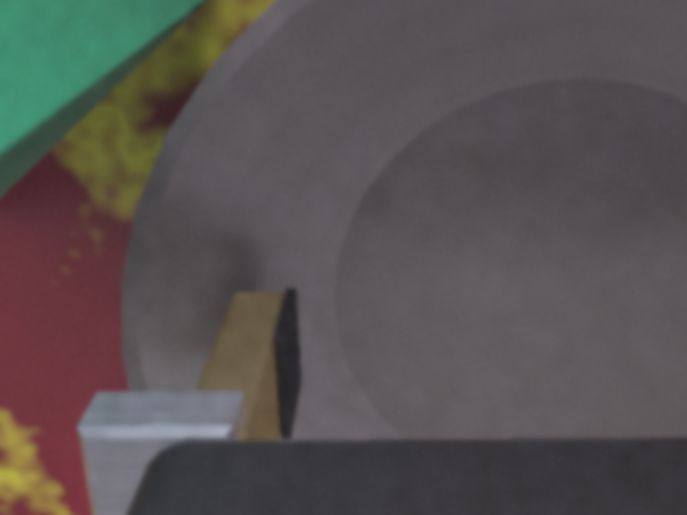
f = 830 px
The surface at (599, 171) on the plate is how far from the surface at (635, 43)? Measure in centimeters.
about 2.5 centimeters

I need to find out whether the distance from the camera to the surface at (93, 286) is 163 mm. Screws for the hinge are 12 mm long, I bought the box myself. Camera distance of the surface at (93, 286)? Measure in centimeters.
about 16.7 centimeters

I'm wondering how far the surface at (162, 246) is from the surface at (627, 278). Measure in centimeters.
about 8.5 centimeters

